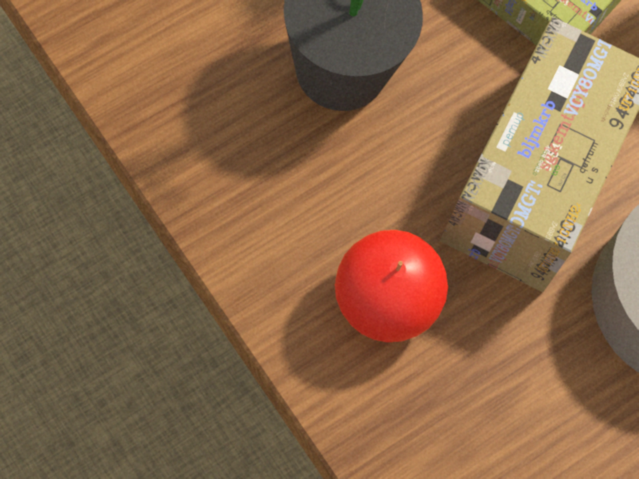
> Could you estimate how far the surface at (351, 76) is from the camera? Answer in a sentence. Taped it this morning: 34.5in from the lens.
That's given as 34.5in.
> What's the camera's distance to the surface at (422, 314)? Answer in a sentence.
The depth is 33.7in.
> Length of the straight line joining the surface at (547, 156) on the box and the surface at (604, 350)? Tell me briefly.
Straight line: 5in.
